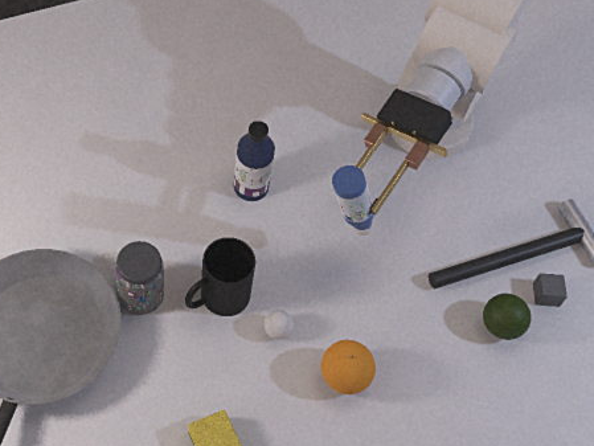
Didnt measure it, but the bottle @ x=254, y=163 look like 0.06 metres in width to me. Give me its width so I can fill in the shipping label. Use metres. about 0.05 metres
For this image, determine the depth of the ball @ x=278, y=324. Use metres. about 1.43 metres
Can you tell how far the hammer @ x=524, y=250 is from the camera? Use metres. about 1.51 metres
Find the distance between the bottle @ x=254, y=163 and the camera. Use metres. about 1.5 metres
